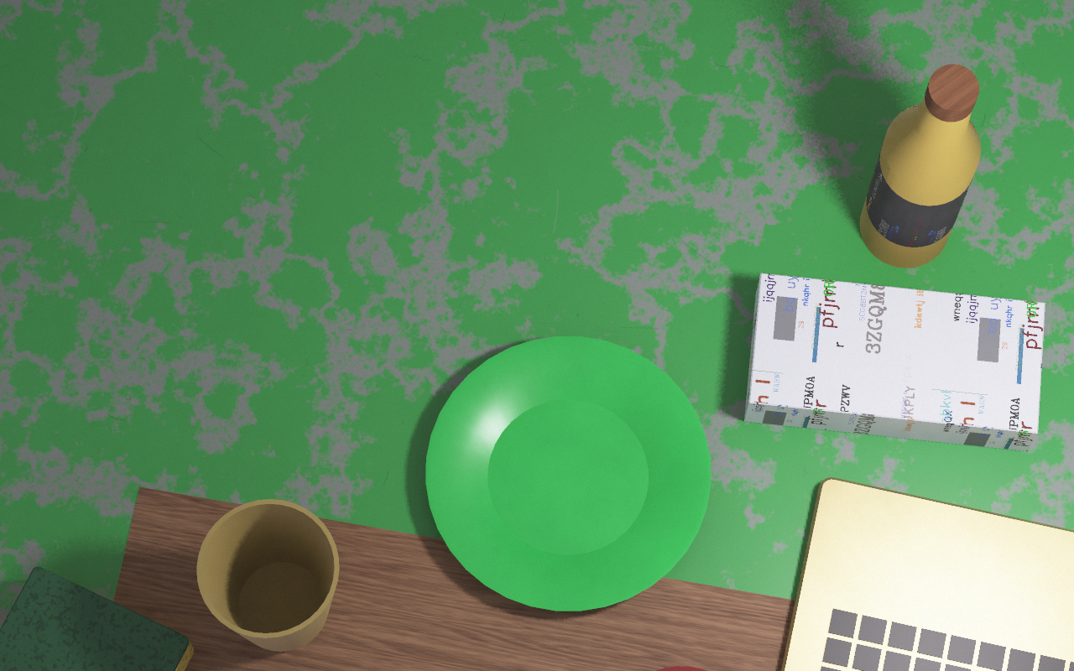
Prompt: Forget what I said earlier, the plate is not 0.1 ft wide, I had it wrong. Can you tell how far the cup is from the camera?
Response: 5.9 ft

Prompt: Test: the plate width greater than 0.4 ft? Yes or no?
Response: yes

